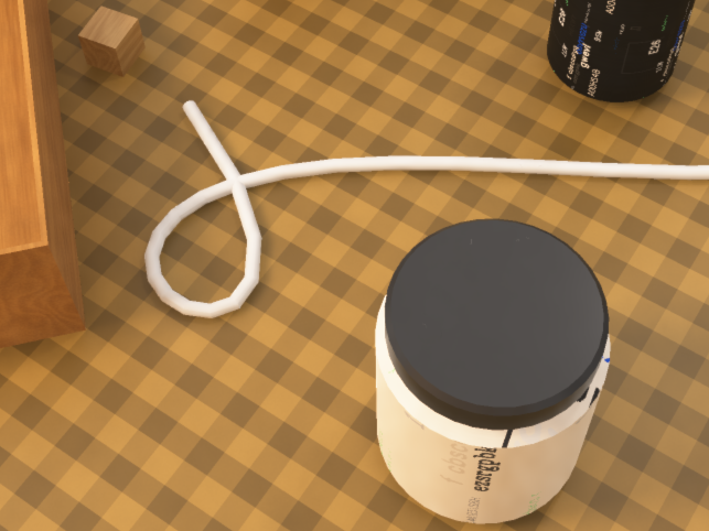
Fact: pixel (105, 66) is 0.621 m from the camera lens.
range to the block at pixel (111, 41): 0.605 m
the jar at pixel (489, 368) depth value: 0.412 m
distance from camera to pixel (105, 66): 0.621 m
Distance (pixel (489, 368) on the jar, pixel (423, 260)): 0.048 m
